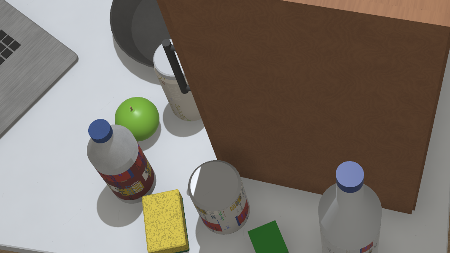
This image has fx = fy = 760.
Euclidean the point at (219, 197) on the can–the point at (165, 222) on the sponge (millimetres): 119
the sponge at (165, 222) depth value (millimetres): 1097
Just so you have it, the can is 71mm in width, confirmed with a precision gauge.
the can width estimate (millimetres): 71
